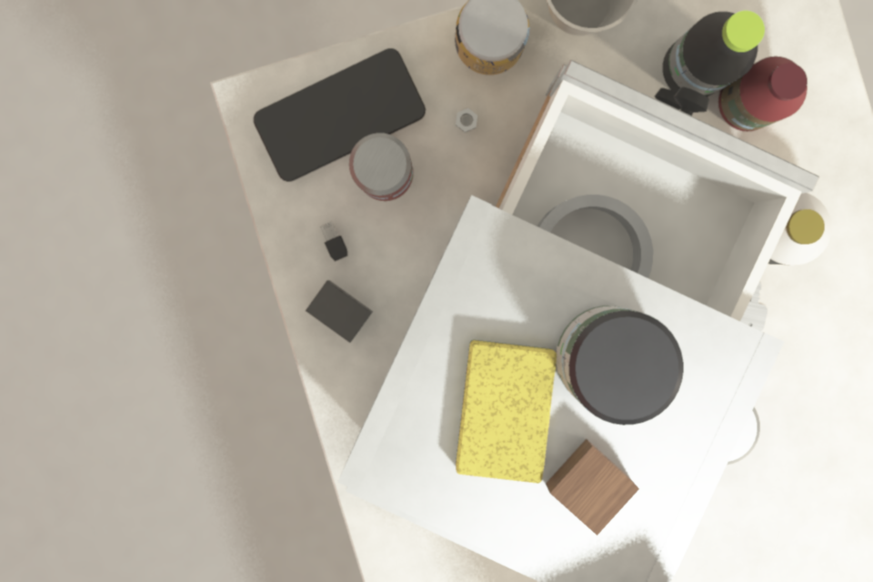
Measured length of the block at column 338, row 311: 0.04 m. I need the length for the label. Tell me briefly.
From what you told me, 0.04 m.
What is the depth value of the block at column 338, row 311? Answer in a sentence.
The depth is 1.09 m.
